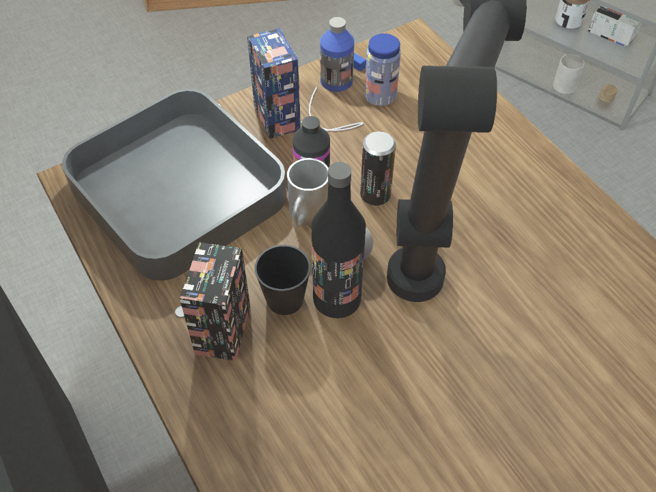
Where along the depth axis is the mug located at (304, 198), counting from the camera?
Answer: about 129.3 cm
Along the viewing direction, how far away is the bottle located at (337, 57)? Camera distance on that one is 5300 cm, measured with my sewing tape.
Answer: That 5300 cm doesn't fit this picture. I'd estimate 147.4 cm.
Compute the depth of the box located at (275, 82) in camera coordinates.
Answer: about 136.6 cm
